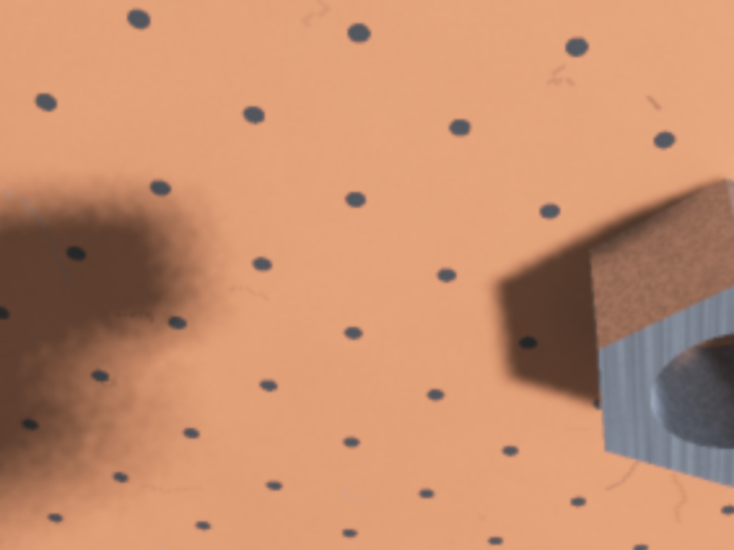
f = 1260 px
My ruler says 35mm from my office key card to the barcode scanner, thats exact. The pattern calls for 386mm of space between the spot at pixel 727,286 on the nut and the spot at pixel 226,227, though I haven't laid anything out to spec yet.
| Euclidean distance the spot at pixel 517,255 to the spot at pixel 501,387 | 30mm |
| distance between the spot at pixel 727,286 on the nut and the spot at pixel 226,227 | 72mm |
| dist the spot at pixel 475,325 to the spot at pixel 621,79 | 50mm |
